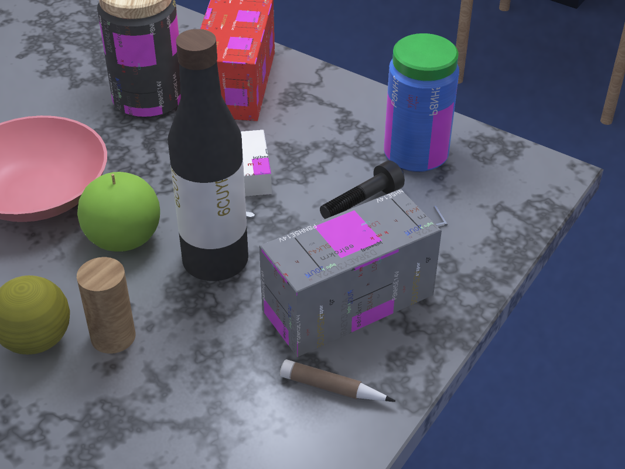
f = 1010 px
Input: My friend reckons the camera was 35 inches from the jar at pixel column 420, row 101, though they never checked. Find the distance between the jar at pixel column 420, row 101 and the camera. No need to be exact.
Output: Roughly 37 inches.
